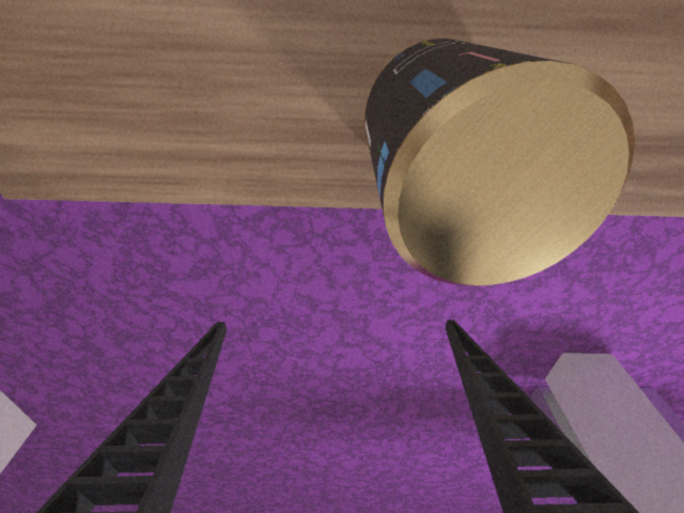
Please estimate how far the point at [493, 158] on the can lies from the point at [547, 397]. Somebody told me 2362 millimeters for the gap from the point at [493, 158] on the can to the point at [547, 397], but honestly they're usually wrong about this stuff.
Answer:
2080 millimeters
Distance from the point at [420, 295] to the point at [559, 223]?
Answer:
1313 millimeters
